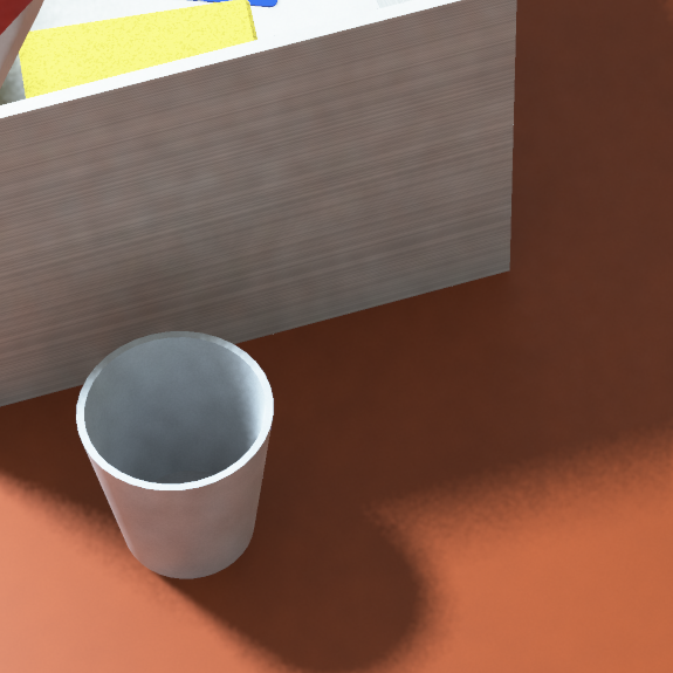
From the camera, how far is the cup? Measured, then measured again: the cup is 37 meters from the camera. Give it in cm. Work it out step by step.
37 meters can't be right, so I'll go by the picture.
Physical size: about 7.0 cm
Endpoints: (103, 487), (272, 413)
Size in the image = sqrt((272 - 103)^2 + (487 - 413)^2) = 184 px
Focal length: about 3070 px
Depth = focal length * physical size / size in the image = 3070 * 7.0 / 184 = 116.8 cm
